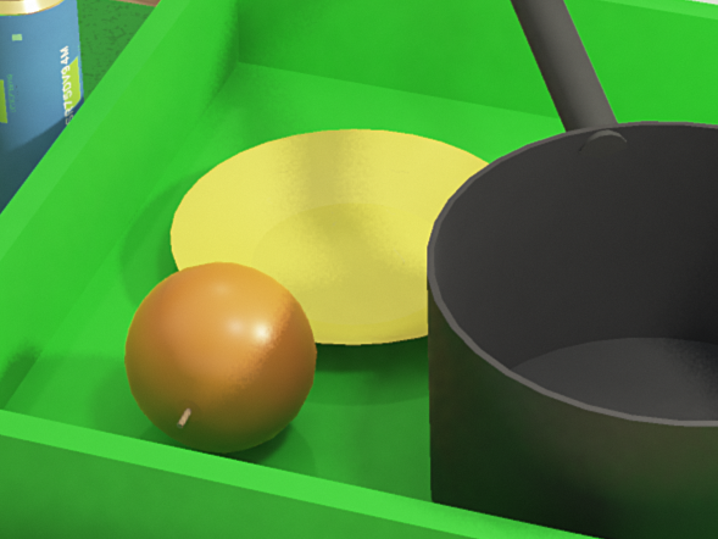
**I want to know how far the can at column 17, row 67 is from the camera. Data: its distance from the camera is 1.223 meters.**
The distance from the camera to the can at column 17, row 67 is 1.223 meters.

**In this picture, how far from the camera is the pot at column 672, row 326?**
The pot at column 672, row 326 sits 1.209 meters from the camera.

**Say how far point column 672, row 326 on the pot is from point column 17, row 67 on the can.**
Going straight from point column 672, row 326 on the pot to point column 17, row 67 on the can covers 0.312 meters.

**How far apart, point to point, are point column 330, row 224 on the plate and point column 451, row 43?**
The segment joining point column 330, row 224 on the plate and point column 451, row 43 has a length of 0.131 meters.

